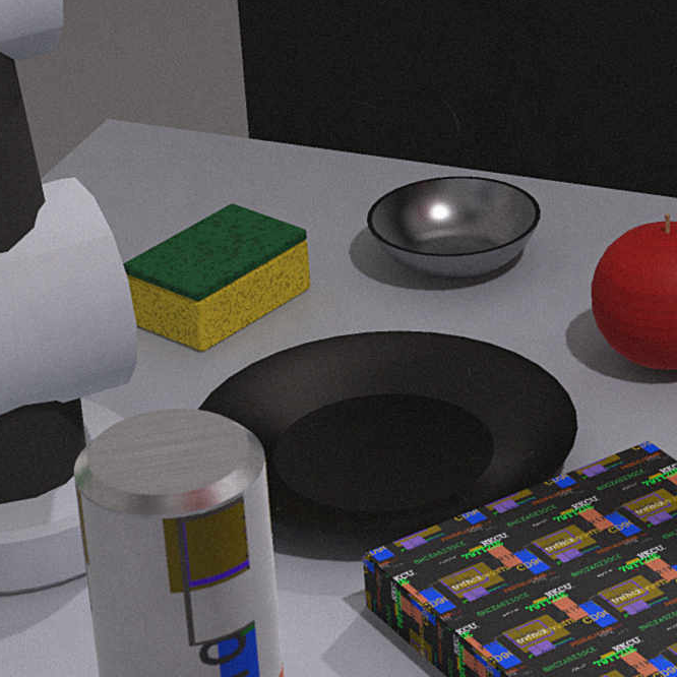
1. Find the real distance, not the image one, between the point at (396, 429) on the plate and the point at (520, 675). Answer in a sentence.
I'd say 257 millimeters.
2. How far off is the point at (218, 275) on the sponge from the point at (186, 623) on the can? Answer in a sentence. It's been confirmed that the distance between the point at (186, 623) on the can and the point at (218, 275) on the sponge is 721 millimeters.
No need to estimate: it's 721 millimeters.
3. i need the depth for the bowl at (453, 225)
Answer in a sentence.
That's 1550 millimeters.
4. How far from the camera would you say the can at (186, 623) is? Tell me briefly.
744 millimeters.
